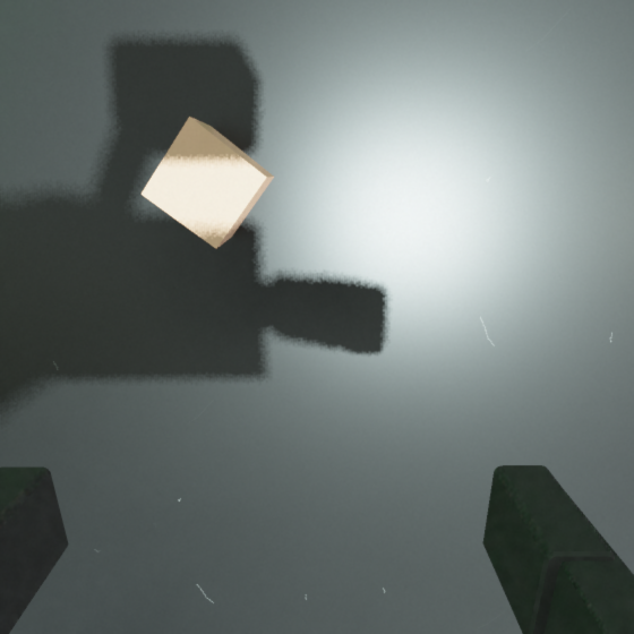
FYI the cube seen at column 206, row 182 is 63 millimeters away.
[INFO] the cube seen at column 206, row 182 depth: 63 millimeters
